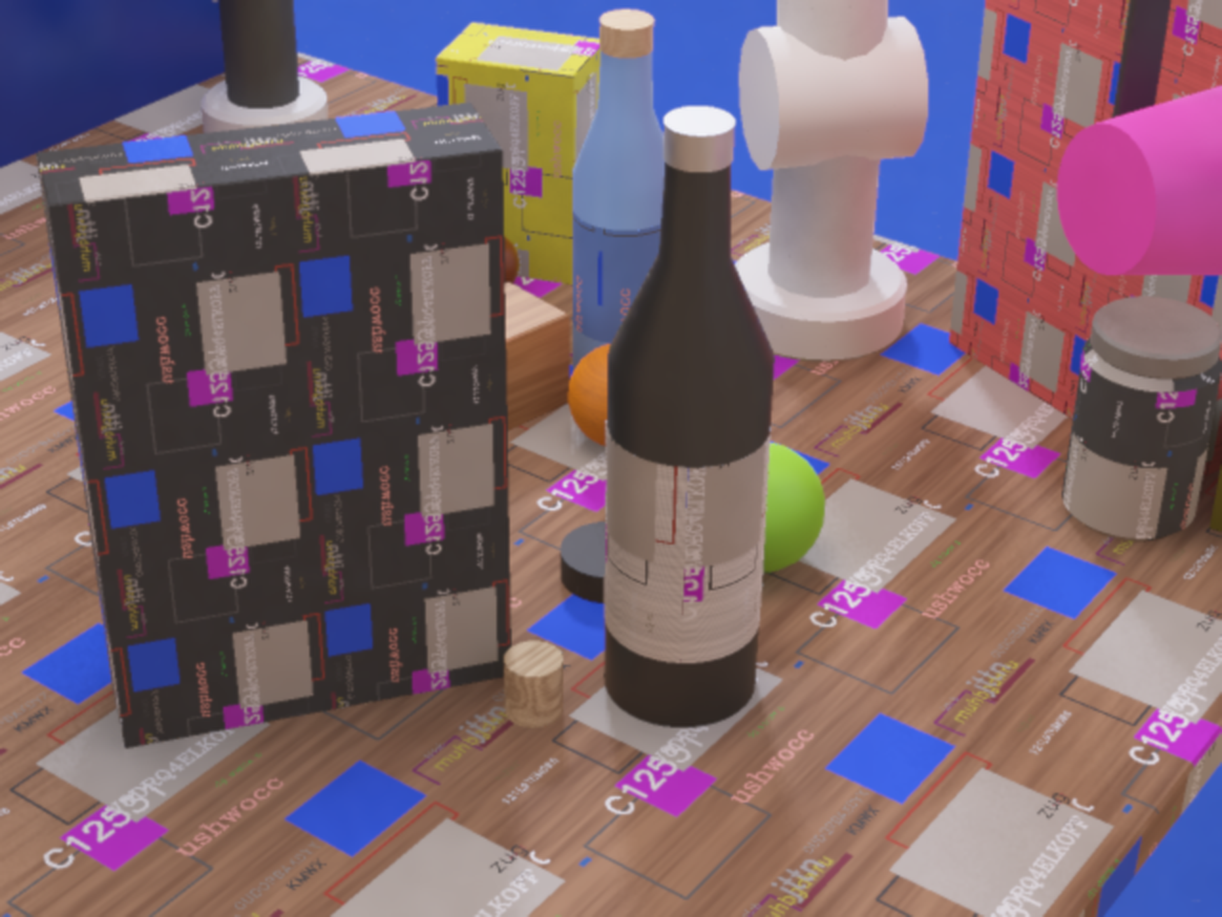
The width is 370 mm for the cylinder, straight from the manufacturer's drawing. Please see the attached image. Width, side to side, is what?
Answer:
About 28 mm, going by the photo. Is 370 mm a typo?
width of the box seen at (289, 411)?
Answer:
Around 193 mm across.
